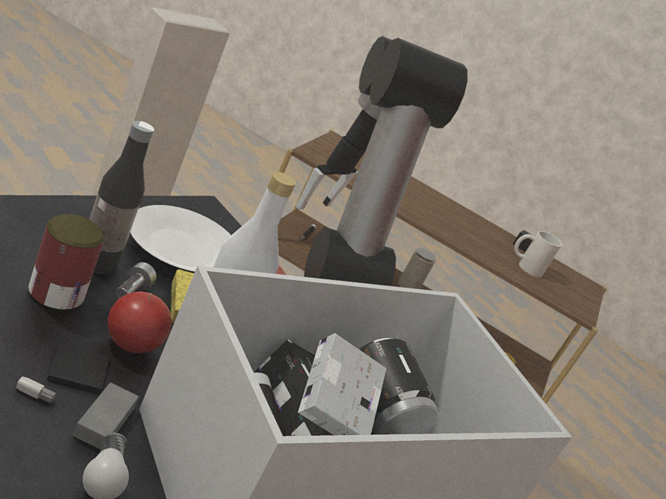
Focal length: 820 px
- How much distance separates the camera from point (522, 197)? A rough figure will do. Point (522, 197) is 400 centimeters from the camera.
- 400 centimeters.
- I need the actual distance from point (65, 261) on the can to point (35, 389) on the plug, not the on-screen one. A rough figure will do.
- 18 centimeters.
